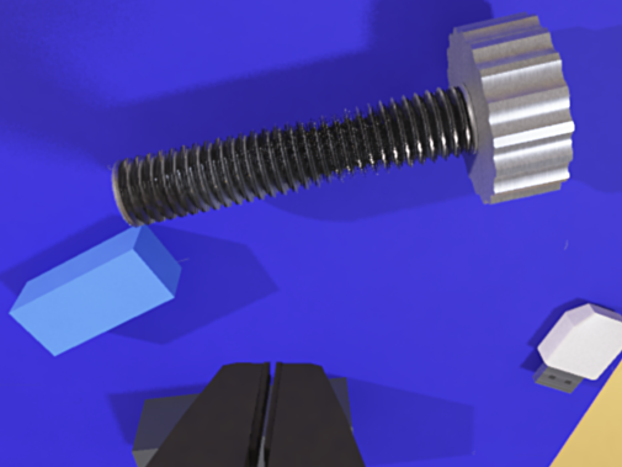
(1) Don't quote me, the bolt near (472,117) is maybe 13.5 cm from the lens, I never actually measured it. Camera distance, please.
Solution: ~12.4 cm
